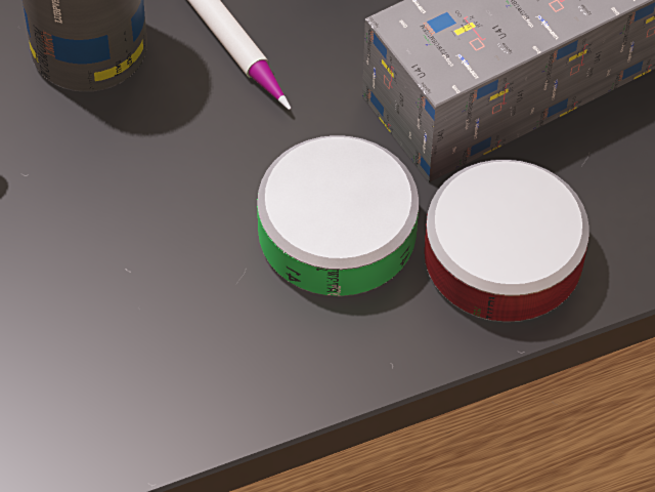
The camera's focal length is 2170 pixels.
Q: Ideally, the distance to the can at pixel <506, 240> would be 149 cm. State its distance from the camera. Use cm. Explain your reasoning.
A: Physical size ≈ 8.3 cm
Endpoints: (426, 233), (586, 248)
Apparent size = √((586 - 426)² + (248 - 233)²) = 161 px
Distance = focal length · physical size / apparent size = 2170 · 8.3 / 161 = 111.9 cm
